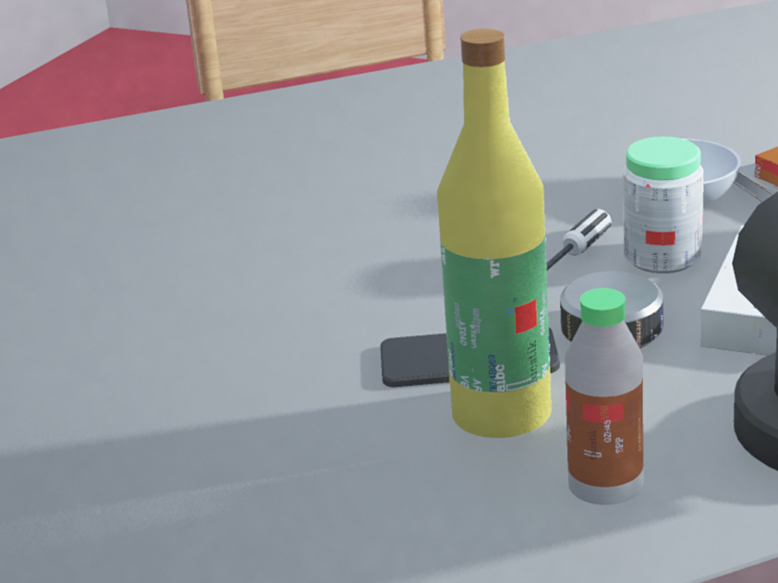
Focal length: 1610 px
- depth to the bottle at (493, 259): 1133 millimetres
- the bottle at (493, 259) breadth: 74 millimetres
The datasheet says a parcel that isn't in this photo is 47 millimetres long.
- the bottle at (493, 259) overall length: 307 millimetres
